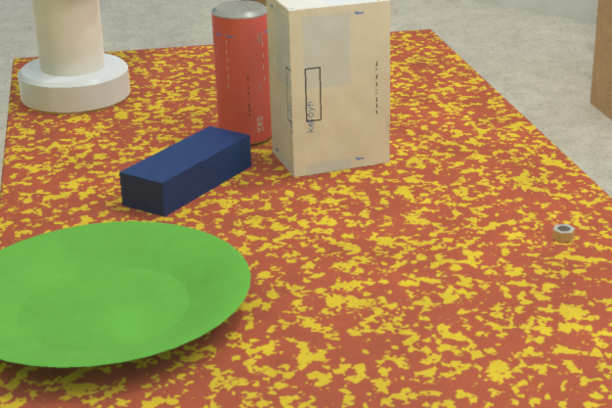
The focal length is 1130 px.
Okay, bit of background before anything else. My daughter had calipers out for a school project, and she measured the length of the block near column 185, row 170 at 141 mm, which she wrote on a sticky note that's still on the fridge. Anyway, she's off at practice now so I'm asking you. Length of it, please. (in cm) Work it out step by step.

Real span = 14.1 cm (given)
There's nothing to calculate: the length is 14.1 cm.
